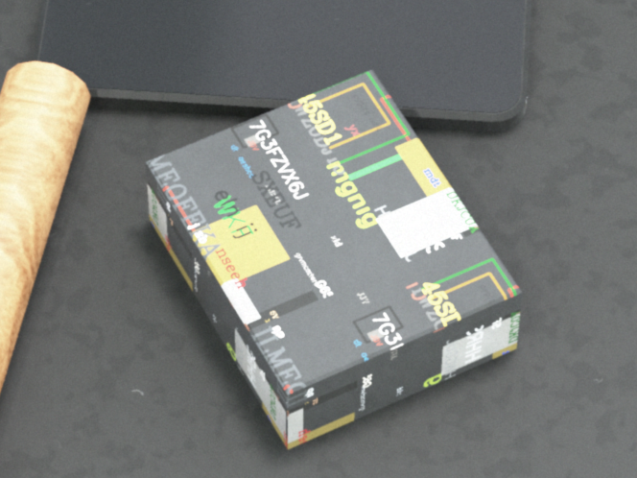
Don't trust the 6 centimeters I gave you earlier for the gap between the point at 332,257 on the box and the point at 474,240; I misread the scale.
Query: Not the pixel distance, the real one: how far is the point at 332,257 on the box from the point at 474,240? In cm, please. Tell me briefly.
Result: About 3.8 centimeters apart.
